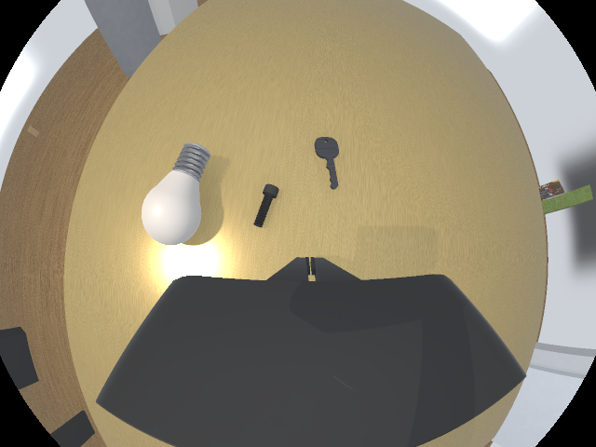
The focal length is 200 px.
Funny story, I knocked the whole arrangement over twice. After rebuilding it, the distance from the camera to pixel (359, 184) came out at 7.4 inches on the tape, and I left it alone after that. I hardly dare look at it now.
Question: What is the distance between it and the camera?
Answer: 7.4 inches.

